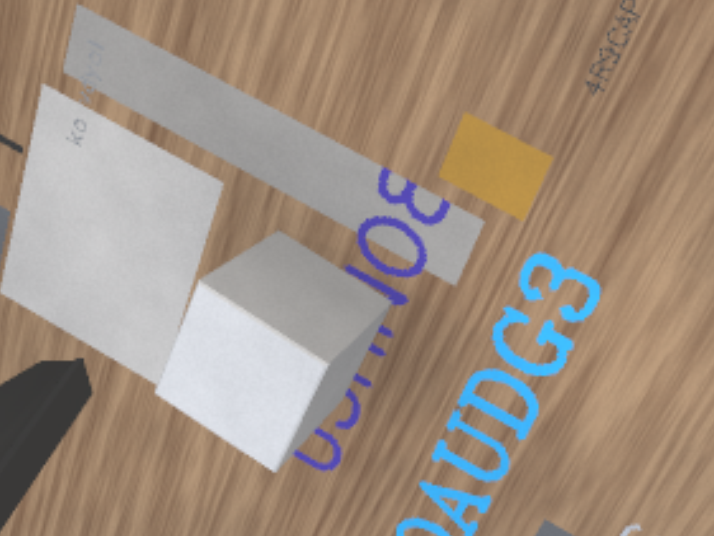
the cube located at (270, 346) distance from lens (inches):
7.3
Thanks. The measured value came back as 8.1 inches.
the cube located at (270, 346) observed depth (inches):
8.1
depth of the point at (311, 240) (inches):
9.2
